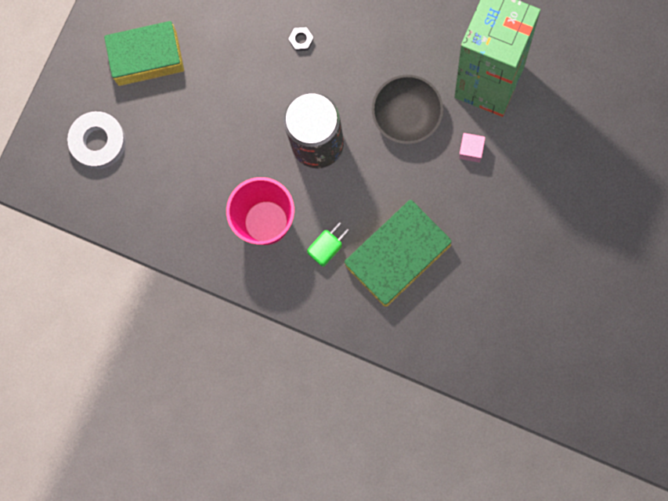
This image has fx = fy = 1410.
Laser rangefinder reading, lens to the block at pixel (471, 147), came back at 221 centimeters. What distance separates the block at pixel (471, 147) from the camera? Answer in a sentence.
Seen from the camera, the block at pixel (471, 147) lies at a depth of 221 centimeters.
